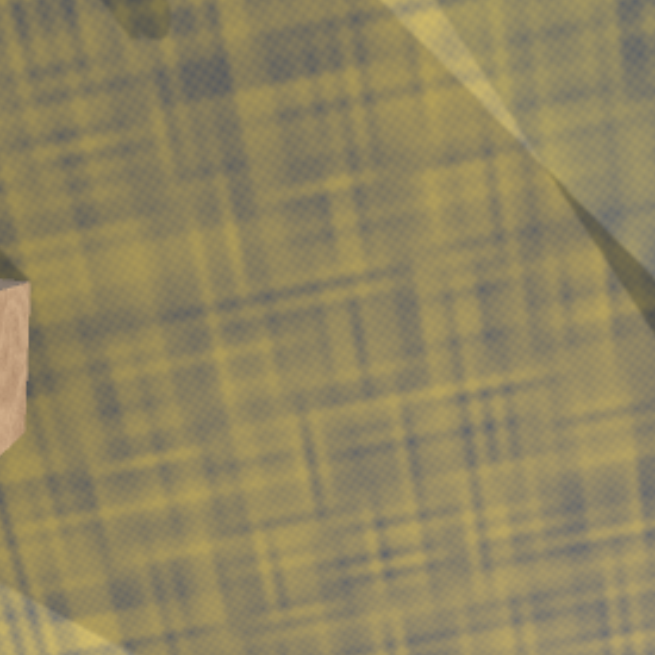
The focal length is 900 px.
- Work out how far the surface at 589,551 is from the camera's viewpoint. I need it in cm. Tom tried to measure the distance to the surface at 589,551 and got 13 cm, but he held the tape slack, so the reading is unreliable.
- Roughly 19.2 cm.
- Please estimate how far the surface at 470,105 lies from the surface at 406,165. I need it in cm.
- Roughly 1.6 cm.
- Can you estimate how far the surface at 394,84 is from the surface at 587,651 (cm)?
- Roughly 12.6 cm.
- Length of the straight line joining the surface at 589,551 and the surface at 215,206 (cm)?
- Roughly 10.6 cm.
